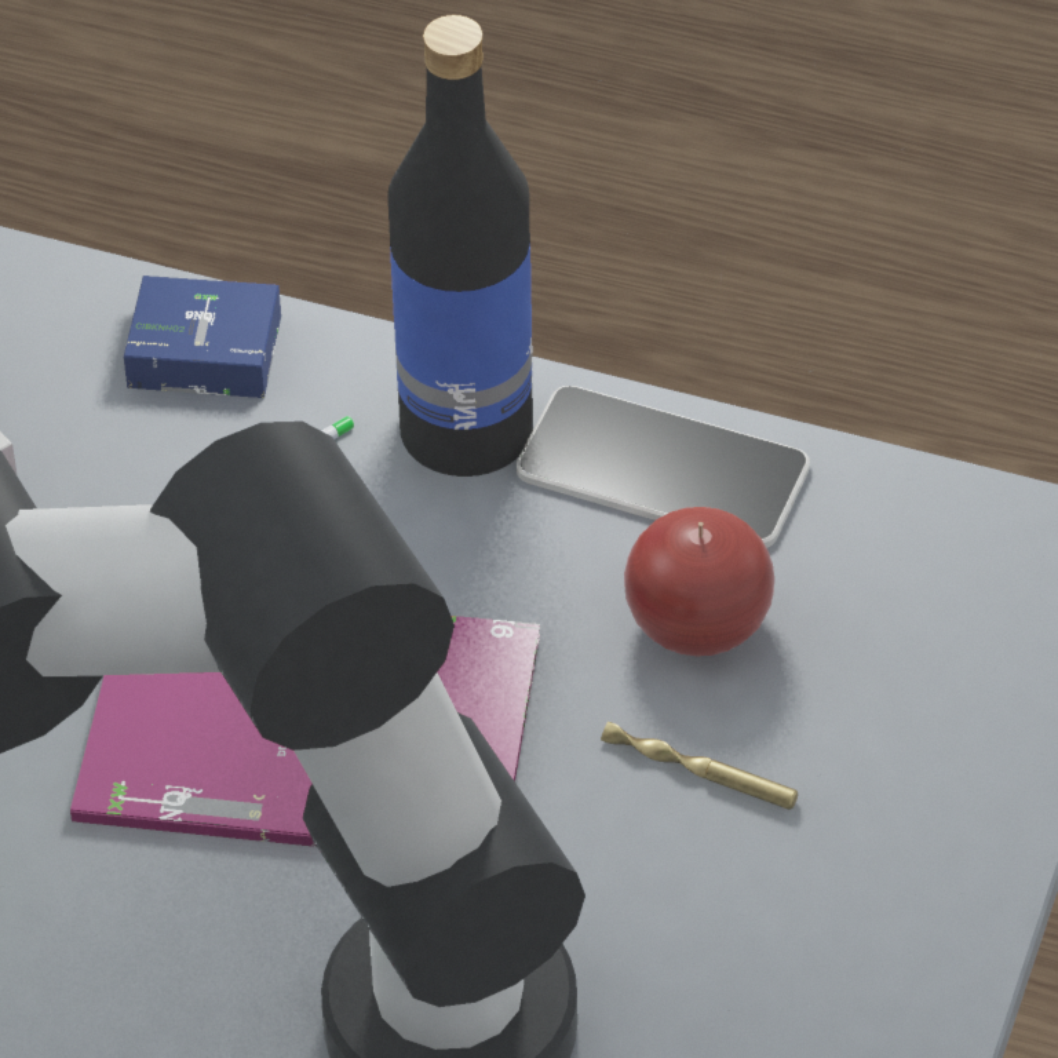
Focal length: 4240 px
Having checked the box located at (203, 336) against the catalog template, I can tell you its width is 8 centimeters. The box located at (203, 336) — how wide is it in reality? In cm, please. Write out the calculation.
Physical size ≈ 8.0 cm (from the question)
No estimate is needed, so the answer is 8.0 cm.
